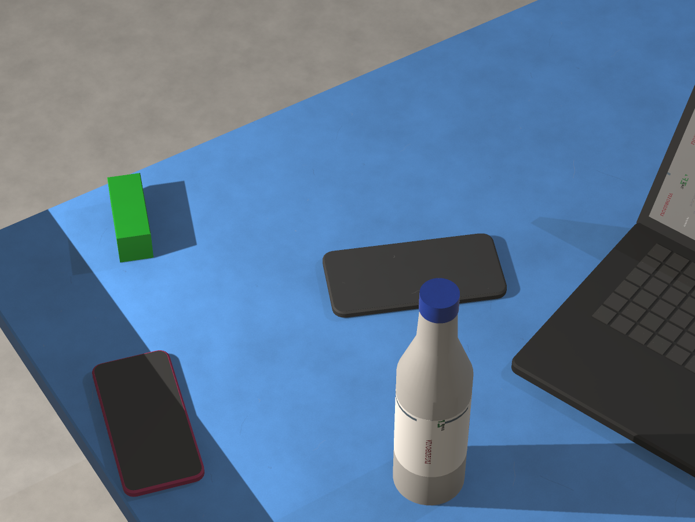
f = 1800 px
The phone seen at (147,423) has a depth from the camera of 1.53m.
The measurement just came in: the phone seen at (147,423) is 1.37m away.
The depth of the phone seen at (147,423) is 1.37m.
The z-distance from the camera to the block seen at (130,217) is 1.48m.
